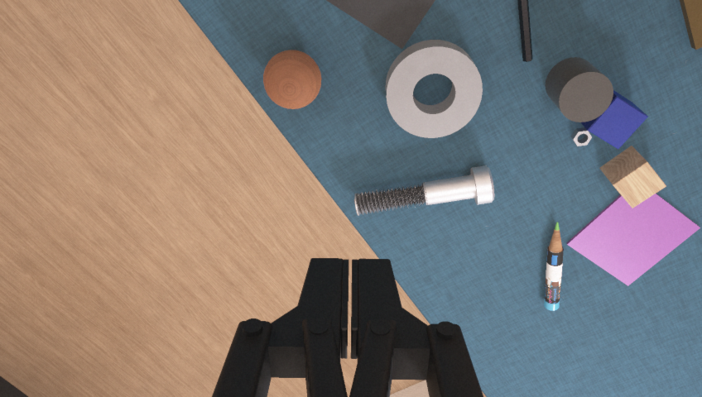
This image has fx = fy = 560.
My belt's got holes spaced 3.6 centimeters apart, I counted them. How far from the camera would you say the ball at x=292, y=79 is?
About 39.6 centimeters from the camera.
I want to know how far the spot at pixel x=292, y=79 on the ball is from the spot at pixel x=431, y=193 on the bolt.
About 14.8 centimeters apart.
